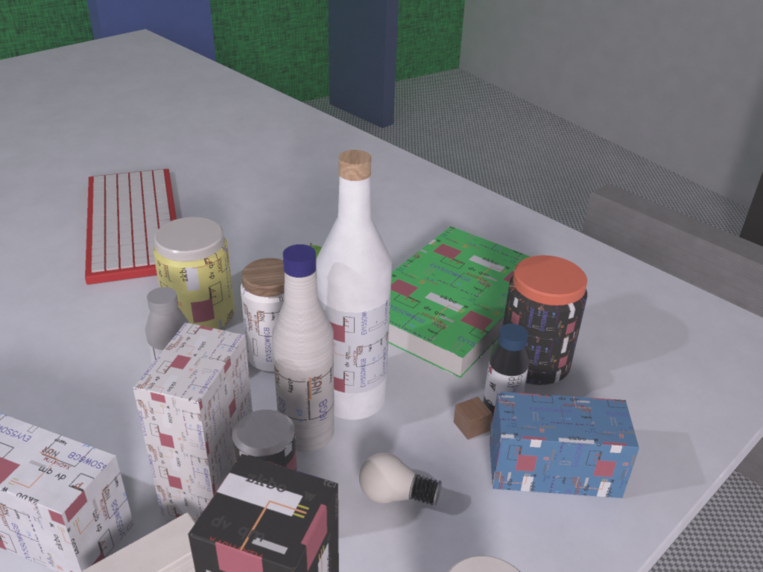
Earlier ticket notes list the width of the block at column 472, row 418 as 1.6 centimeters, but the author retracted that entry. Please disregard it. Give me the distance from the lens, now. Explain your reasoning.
Actual size ≈ 4.1 cm
Edges: (455, 424), (489, 411)
Size in the image = √((489 - 455)² + (424 - 411)²) = 36 px
Focal length ≈ 750 px
Distance from the camera = focal length × actual size / size in the image = 750 × 4.1 / 36 = 85.4 cm
